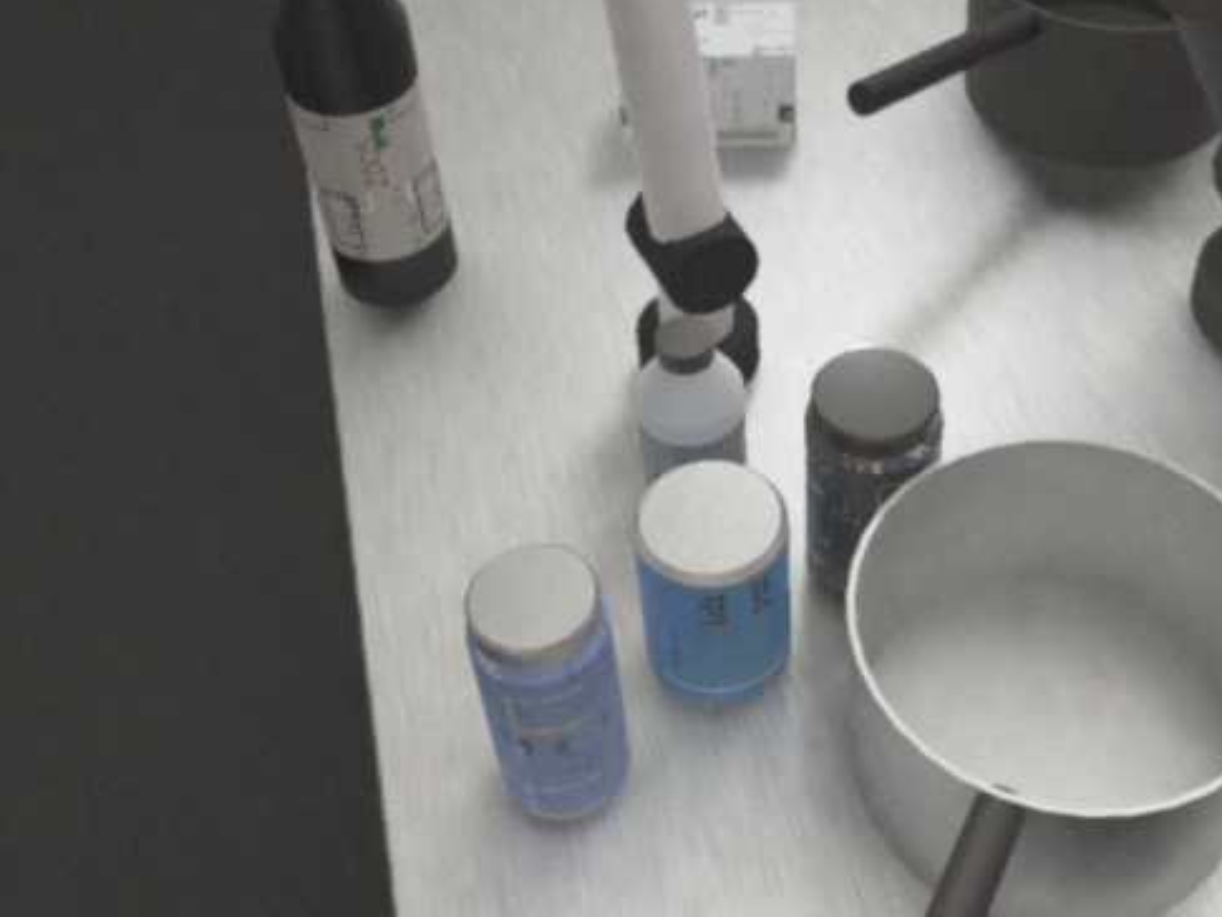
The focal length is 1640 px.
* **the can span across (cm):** 7
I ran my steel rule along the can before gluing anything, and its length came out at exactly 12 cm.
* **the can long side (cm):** 12
